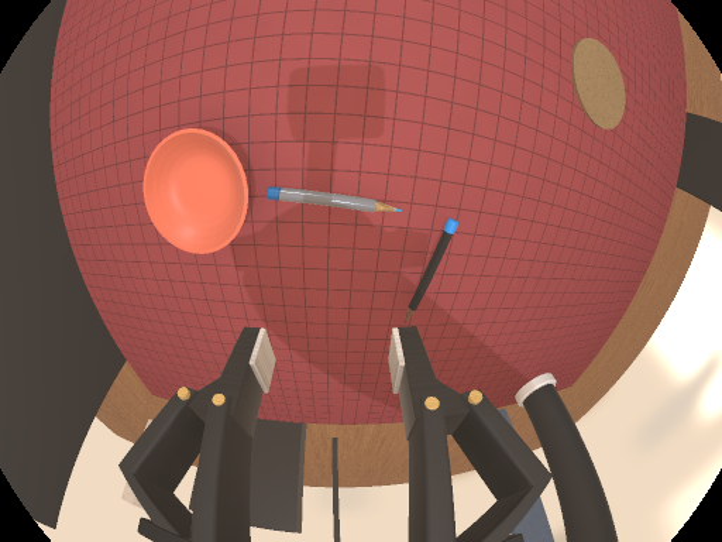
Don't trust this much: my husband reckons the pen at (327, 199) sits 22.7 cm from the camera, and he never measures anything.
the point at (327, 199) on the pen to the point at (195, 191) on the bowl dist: 11.5 cm
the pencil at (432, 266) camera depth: 22.1 cm
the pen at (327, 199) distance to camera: 18.4 cm
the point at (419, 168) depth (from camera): 18.5 cm
